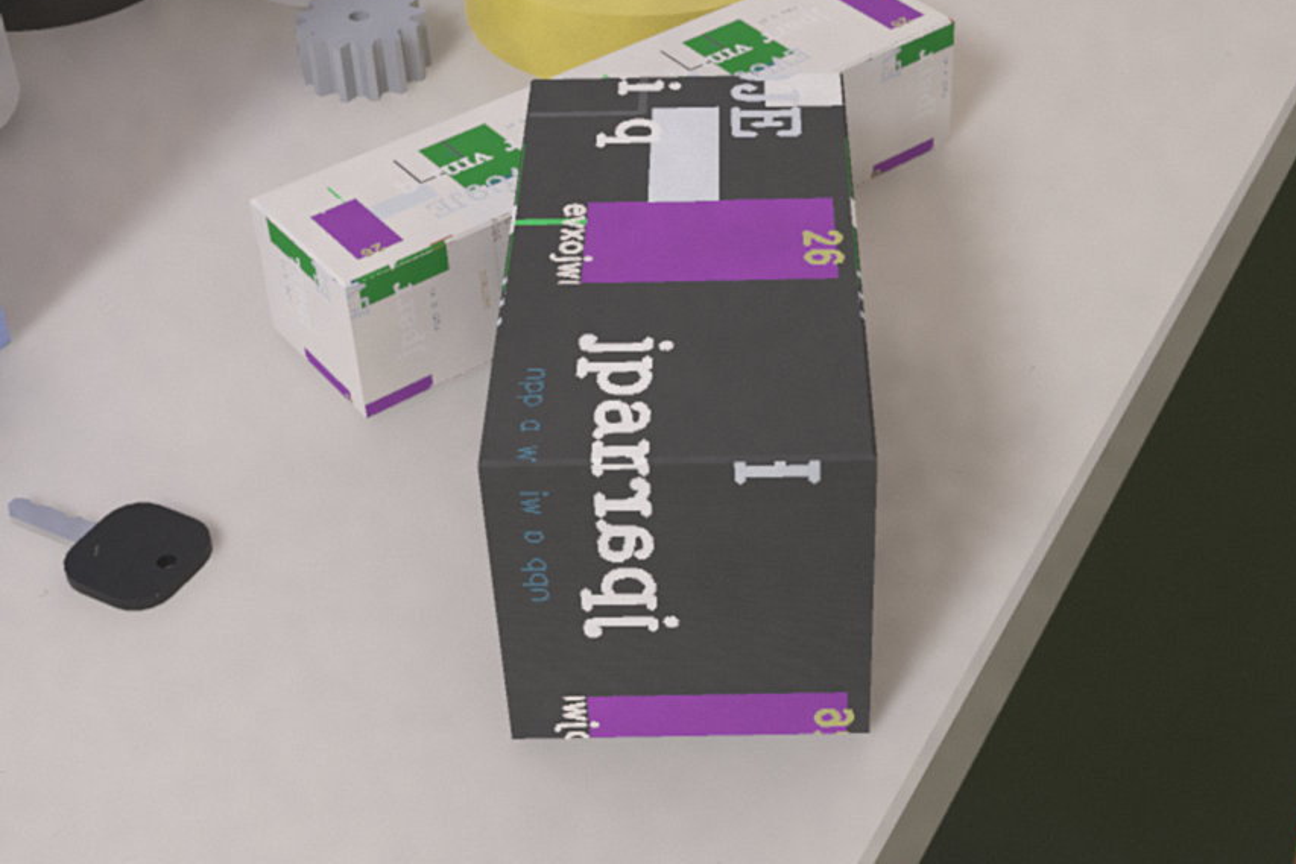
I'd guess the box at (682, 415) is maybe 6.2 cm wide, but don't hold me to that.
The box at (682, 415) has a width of 6.6 cm.
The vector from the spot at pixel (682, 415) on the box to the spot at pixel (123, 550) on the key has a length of 14.1 cm.
